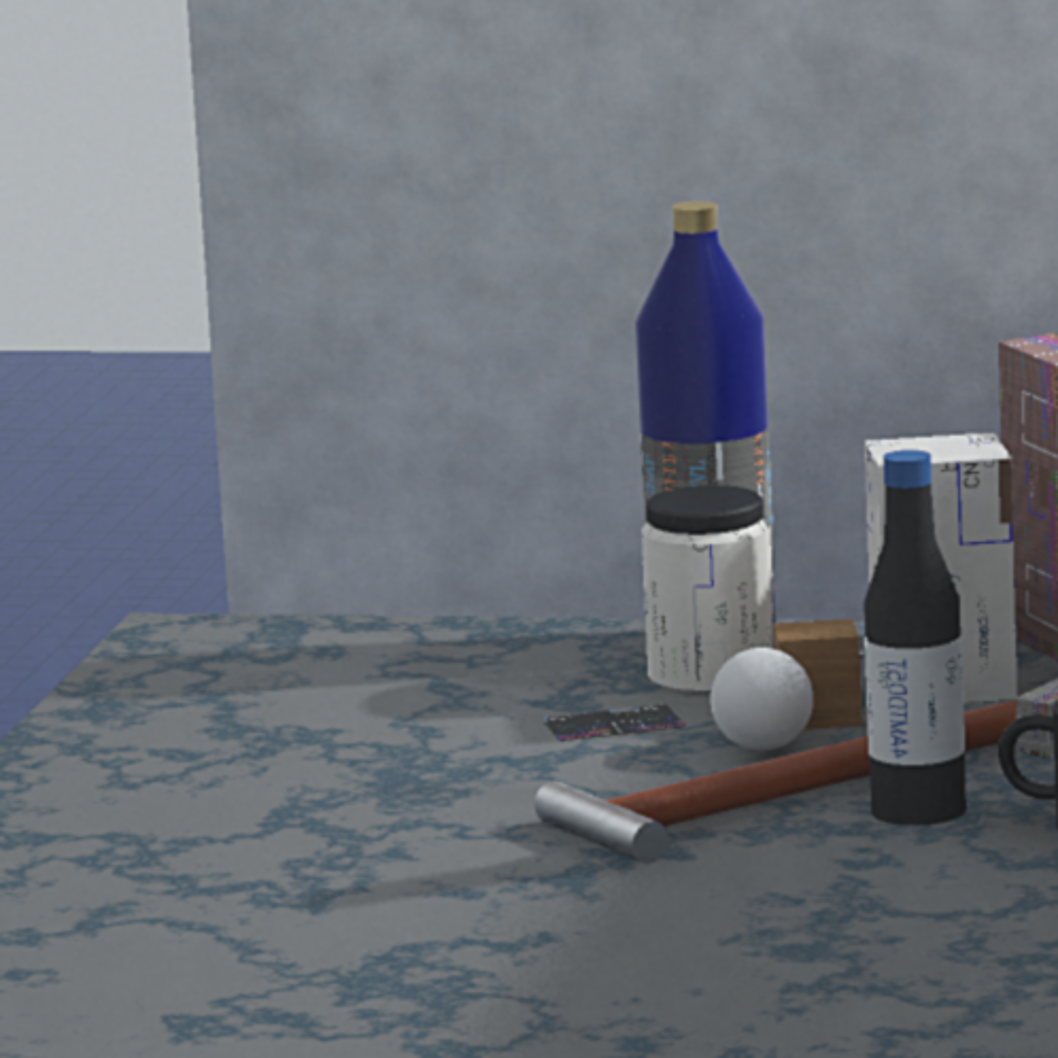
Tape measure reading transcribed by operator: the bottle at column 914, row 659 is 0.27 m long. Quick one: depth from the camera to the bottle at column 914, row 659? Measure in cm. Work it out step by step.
Actual span ≈ 27.0 cm (as stated)
Edges: (907, 450), (918, 824)
Apparent span = √((918 - 907)² + (824 - 450)²) = 374 px
Focal length ≈ 5670 px
Distance from the camera = focal length · actual span / apparent span = 5670 · 27.0 / 374 = 409.3 cm
